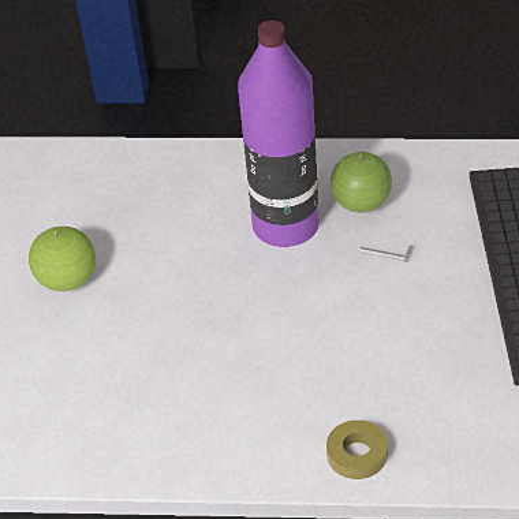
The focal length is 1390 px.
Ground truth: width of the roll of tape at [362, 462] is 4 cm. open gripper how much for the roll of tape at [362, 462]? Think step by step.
Real span = 4.0 cm (your figure)
No estimate is needed, so the answer is 4.0 cm.
